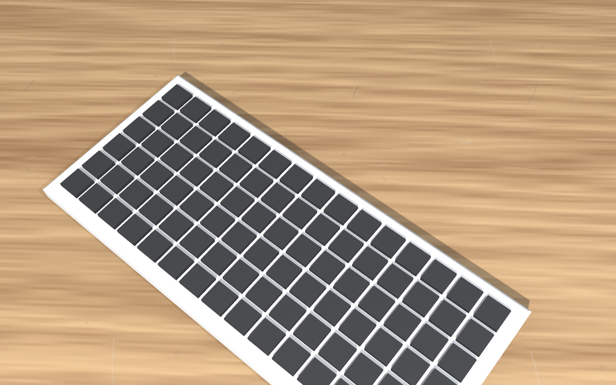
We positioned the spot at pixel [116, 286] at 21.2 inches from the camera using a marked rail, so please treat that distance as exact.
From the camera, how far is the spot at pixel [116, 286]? The stated value is 21.2 inches.
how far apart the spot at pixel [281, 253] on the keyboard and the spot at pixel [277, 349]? It comes to 3.1 inches.
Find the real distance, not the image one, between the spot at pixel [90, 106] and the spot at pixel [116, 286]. 7.6 inches
